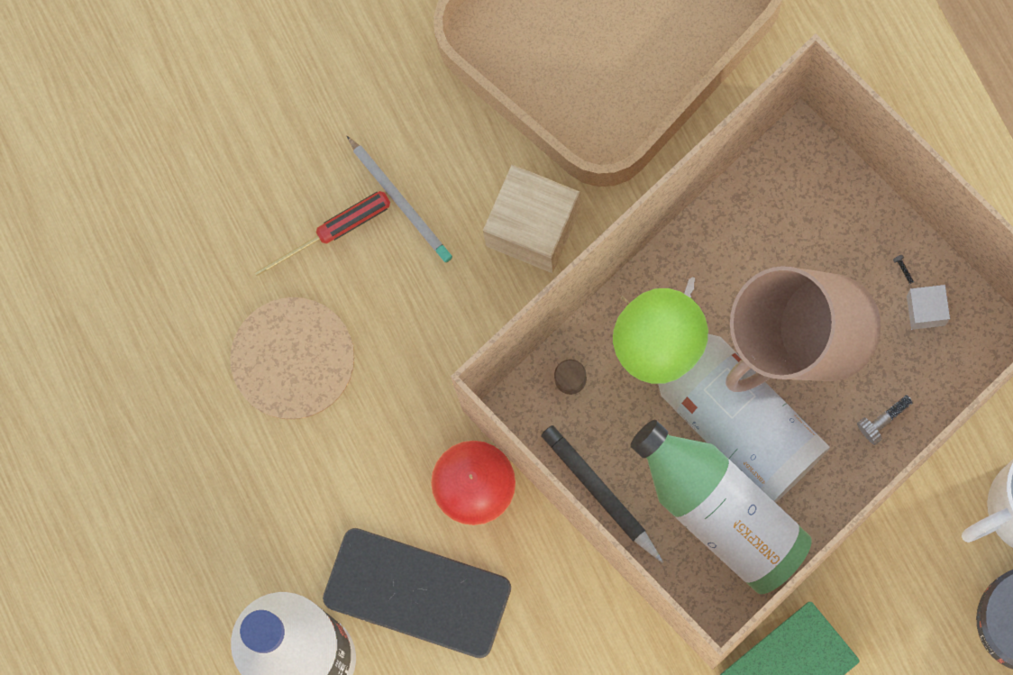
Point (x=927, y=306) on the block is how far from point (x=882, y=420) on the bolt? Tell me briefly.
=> My estimate is 0.1 meters.
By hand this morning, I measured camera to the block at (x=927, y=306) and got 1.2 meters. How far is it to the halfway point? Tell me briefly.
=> That comes to 0.6 meters.
